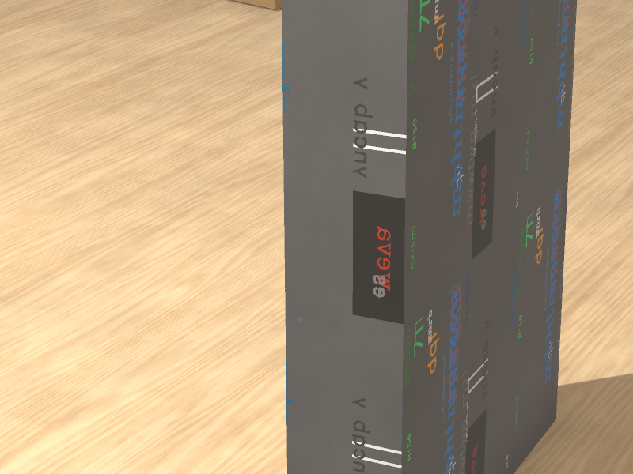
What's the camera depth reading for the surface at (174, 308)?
106.3 cm

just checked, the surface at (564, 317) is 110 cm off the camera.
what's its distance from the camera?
110 cm

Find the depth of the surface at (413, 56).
69.5 cm

